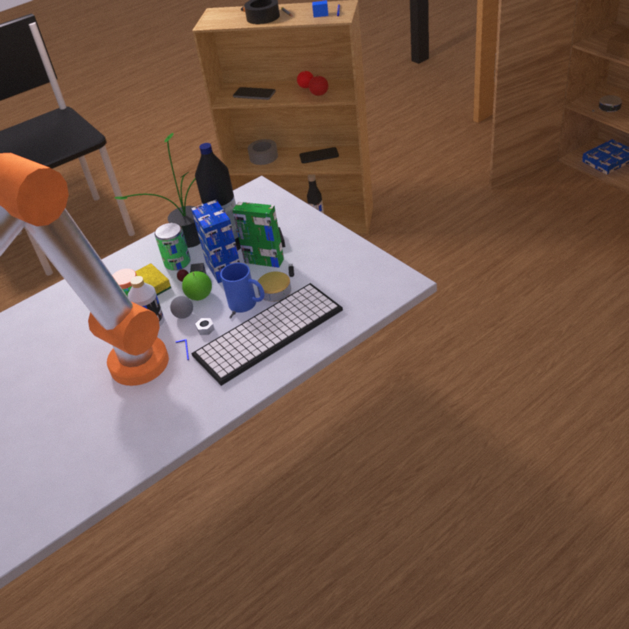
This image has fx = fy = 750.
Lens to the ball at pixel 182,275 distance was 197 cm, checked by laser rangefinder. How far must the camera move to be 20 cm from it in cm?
177 cm
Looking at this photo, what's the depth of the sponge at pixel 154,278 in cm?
197 cm
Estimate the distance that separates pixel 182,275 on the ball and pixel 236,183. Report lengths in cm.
120 cm
